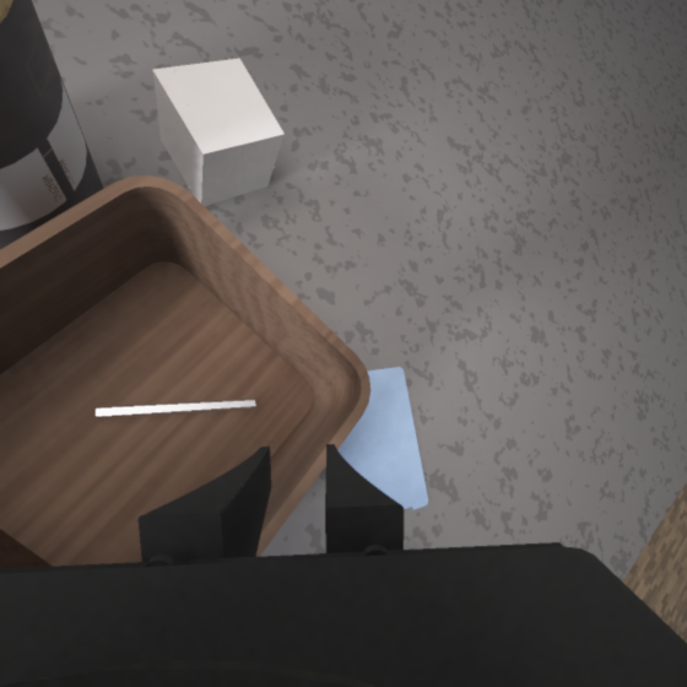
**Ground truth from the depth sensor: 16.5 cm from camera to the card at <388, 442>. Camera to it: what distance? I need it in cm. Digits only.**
16.5

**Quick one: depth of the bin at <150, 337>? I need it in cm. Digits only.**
13.4

